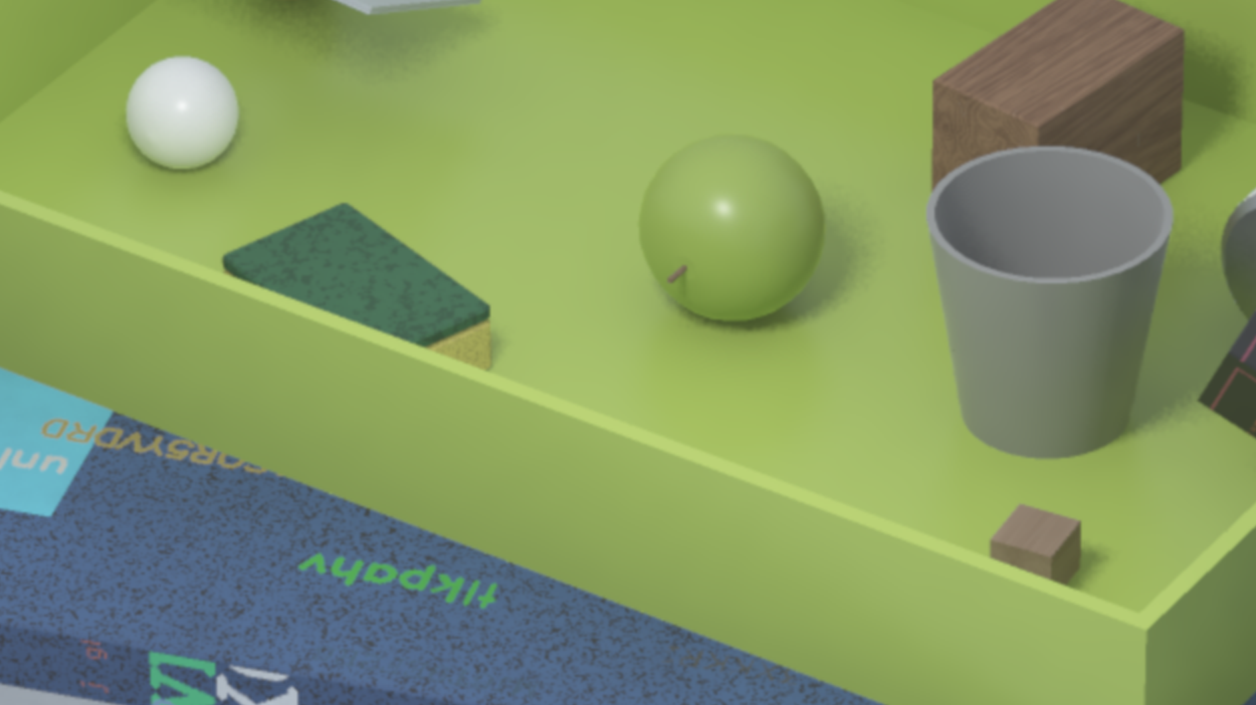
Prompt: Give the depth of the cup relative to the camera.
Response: 3.99 meters.

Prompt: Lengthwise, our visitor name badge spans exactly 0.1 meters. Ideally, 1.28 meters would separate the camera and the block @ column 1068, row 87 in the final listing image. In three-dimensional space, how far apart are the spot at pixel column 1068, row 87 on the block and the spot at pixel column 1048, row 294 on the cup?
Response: 0.16 meters.

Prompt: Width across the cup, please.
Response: 0.08 meters.

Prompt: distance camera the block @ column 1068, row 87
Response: 4.13 meters.

